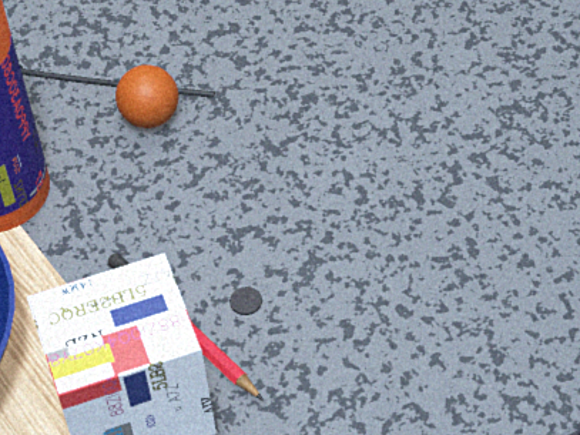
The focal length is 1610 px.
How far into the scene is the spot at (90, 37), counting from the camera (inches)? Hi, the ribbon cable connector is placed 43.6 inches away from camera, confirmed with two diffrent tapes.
Depth: 42.3 inches.
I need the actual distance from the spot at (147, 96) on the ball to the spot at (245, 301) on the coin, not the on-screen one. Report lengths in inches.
They're about 5.9 inches apart.
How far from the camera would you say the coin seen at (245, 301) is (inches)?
The coin seen at (245, 301) sits about 36.8 inches away.
